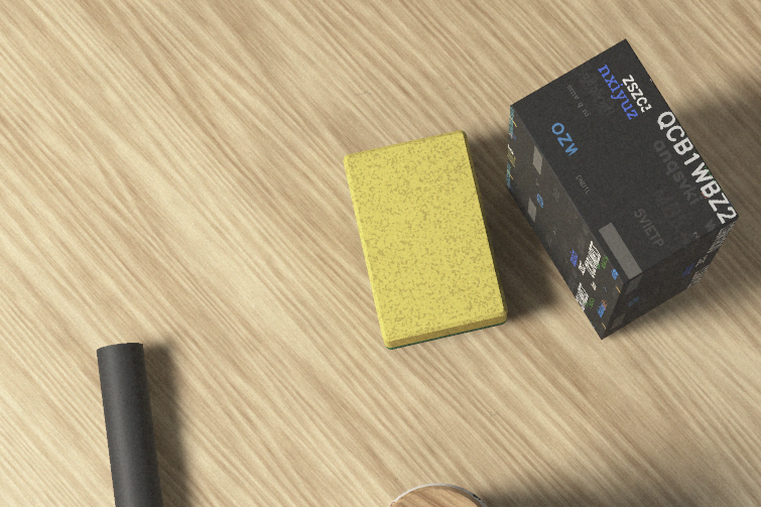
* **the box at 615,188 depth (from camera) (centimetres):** 90.9
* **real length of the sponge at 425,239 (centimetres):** 10.8
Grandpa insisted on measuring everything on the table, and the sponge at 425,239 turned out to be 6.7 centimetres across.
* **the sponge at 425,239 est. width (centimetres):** 6.7
